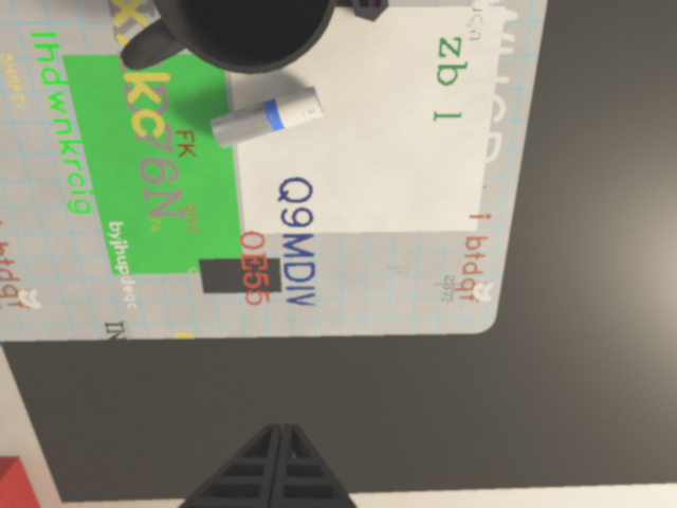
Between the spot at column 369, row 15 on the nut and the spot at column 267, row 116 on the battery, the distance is 8 cm.
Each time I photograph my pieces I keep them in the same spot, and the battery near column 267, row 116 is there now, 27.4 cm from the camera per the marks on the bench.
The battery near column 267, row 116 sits 27.4 cm from the camera.
